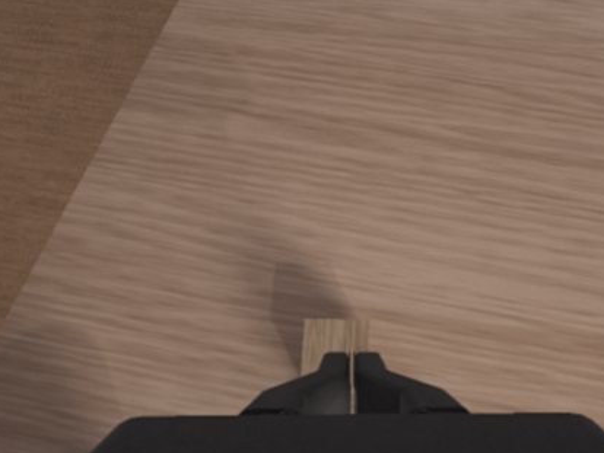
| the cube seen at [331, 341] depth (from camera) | 28.5 centimeters |
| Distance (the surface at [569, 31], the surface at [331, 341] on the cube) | 47.6 centimeters |
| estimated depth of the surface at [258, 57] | 49.4 centimeters |
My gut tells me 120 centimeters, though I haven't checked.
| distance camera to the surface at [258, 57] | 49.4 centimeters |
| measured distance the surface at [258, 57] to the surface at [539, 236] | 36.3 centimeters |
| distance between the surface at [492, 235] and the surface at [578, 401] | 15.1 centimeters |
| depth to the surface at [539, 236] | 35.4 centimeters |
